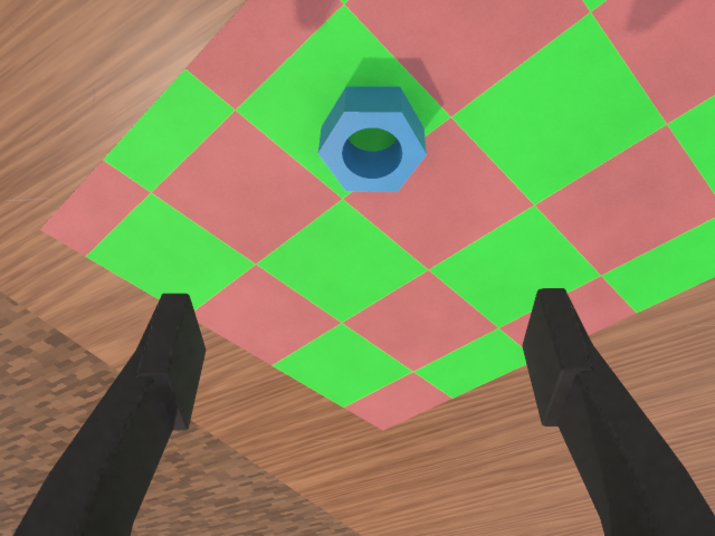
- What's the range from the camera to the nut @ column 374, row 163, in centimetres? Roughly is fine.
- That's 22 cm.
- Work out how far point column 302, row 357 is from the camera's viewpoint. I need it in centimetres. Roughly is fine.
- Around 32 cm.
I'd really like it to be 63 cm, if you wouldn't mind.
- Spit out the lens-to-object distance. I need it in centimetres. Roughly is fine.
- The depth is 32 cm.
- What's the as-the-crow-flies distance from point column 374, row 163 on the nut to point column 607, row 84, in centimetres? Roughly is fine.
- Straight line: 8 cm.
